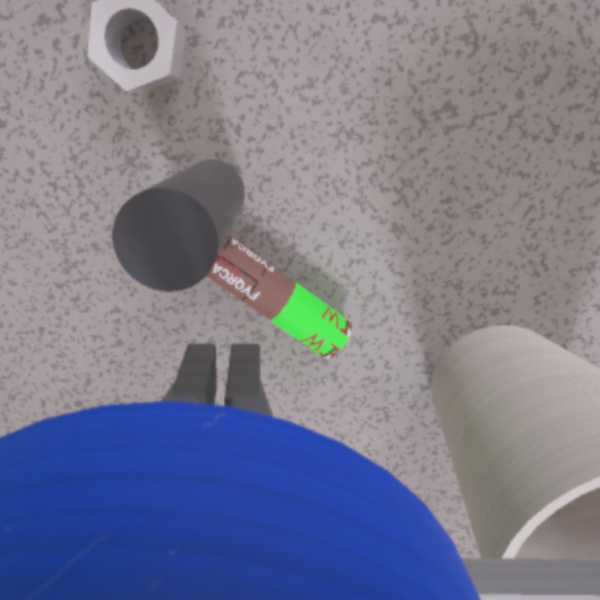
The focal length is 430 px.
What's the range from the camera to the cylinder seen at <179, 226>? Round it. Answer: ~0.11 meters
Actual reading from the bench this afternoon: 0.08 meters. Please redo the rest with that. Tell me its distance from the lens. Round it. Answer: 0.08 meters
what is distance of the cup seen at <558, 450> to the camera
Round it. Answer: ~0.1 meters
